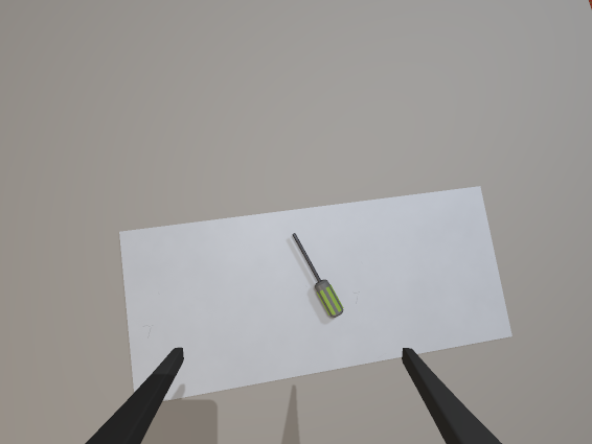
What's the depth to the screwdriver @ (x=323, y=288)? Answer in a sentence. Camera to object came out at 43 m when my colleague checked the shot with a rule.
It looks closer to 43.3 centimeters, so I'd double-check that 43 m.
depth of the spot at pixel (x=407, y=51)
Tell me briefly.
Looks like 52.8 centimeters.
